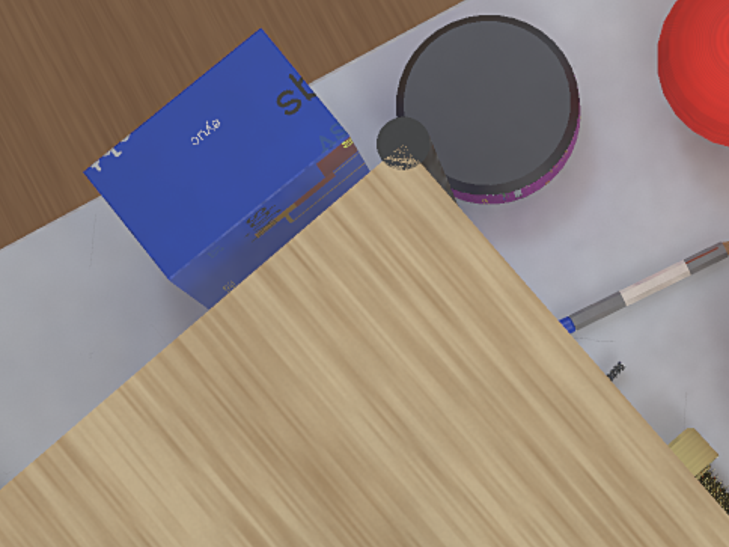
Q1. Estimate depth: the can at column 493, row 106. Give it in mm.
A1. 1153 millimeters, roughly.

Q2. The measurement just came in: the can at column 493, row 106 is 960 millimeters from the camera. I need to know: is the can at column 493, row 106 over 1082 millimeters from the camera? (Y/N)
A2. N

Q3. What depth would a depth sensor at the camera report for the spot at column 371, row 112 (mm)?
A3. 994 millimeters.

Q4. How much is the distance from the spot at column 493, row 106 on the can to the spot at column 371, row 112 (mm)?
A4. 58 millimeters

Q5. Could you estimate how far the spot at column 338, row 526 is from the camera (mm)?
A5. The camera is 406 millimeters from the spot at column 338, row 526.

